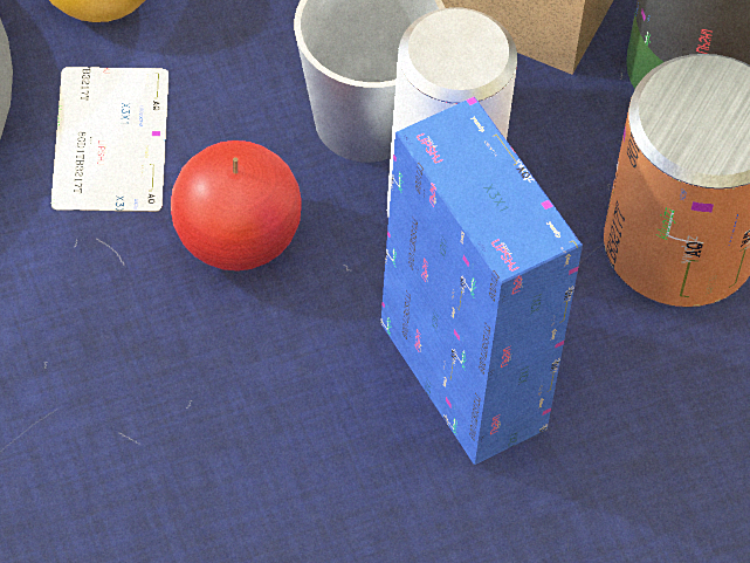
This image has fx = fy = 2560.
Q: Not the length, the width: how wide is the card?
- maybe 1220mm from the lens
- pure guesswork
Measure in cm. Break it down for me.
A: Distance ~ 127.1 cm
Edge pixels: (57, 136), (164, 142)
Size in the image = sqrt((164 - 57)**2 + (142 - 136)**2) = 107 px
True size = distance * size in the image / focal length = 127.1 * 107 / 2560 = 5.3 cm
